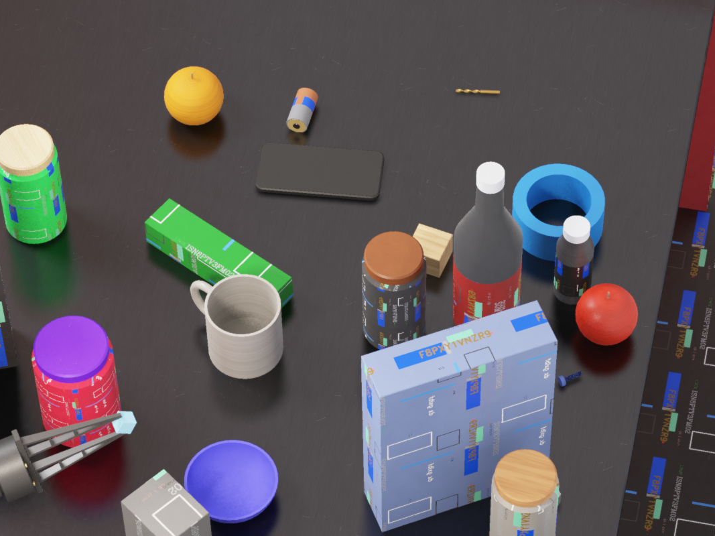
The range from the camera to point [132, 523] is 10.4 feet.
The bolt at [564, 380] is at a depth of 11 feet.
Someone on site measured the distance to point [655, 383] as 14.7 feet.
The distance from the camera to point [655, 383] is 14.7 feet.
